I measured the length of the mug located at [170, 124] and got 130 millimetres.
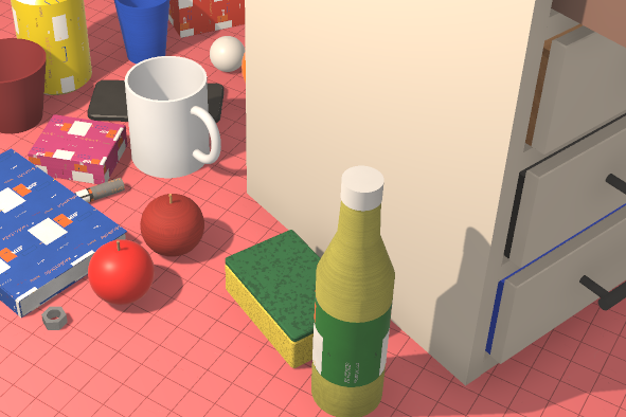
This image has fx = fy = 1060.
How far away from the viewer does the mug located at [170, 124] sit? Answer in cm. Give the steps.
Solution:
True size = 13.0 cm (your figure)
Edge pixels: (167, 56), (178, 177)
Apparent size = sqrt((178 - 167)**2 + (177 - 56)**2) = 121 px
Distance from the camera = focal length * true size / apparent size = 1060 * 13.0 / 121 = 113.9 cm
